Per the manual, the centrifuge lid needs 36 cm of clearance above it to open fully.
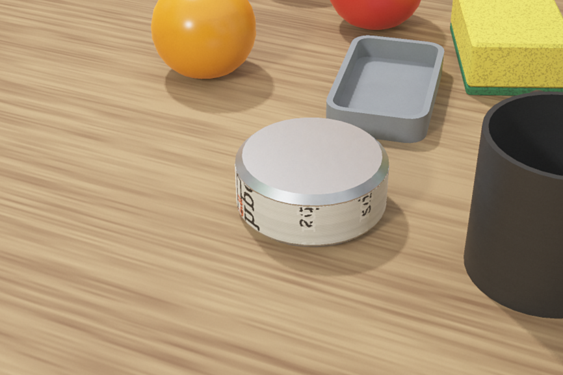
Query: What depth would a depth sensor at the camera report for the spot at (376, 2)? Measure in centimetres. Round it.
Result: approx. 67 cm
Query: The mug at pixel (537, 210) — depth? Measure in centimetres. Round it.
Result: approx. 42 cm
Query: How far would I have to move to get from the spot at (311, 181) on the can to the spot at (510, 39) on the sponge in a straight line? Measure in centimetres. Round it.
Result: approx. 21 cm
